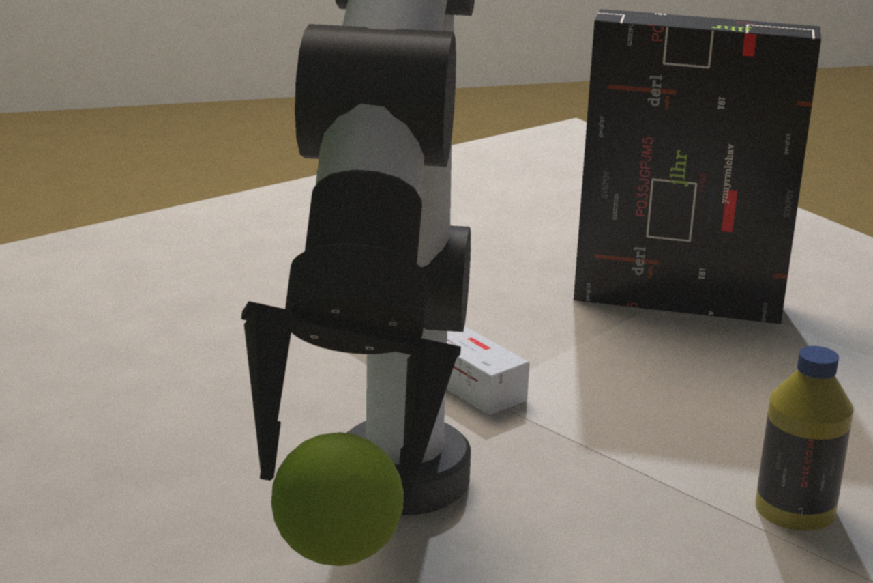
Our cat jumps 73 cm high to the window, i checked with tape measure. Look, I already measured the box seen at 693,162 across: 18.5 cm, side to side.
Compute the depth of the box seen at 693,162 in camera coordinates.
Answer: Approx. 126.7 cm
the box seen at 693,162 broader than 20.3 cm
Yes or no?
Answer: No
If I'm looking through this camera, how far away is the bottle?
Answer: Approx. 98.8 cm
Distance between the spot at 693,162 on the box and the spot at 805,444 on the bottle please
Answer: Approx. 35.2 cm
